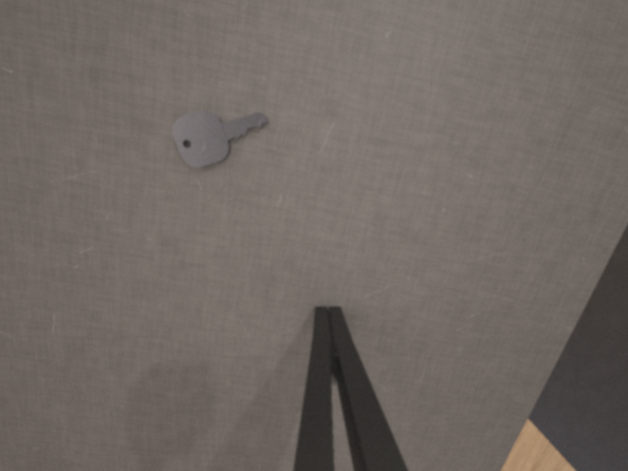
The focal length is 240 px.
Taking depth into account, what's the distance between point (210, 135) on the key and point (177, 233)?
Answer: 5.6 cm.
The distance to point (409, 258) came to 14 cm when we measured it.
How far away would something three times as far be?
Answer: 42 cm.
